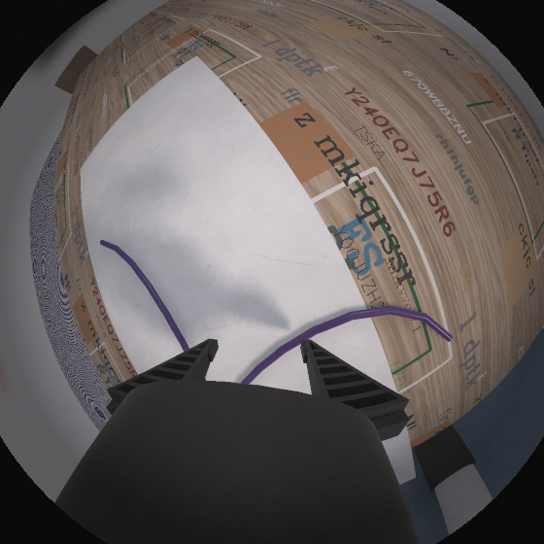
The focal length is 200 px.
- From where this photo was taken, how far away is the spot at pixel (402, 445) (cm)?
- about 11.7 cm
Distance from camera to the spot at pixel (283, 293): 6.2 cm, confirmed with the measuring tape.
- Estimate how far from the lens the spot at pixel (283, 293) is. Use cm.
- 6.2 cm
